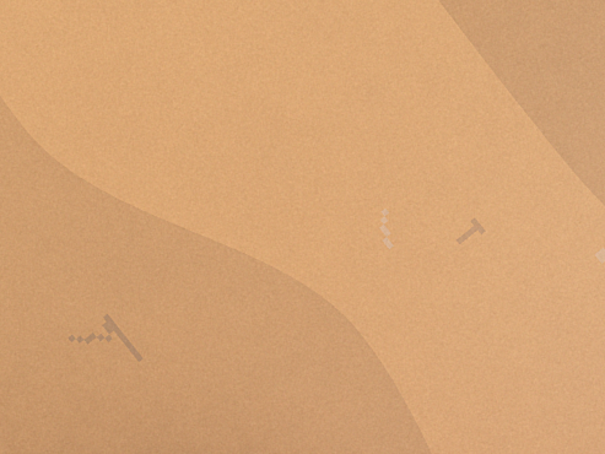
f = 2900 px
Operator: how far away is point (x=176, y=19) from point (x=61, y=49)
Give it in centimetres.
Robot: About 1.5 cm apart.
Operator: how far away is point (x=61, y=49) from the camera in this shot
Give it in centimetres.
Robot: About 36.6 cm.
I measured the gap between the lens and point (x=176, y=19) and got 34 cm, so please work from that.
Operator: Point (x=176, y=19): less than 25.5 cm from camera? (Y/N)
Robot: N.
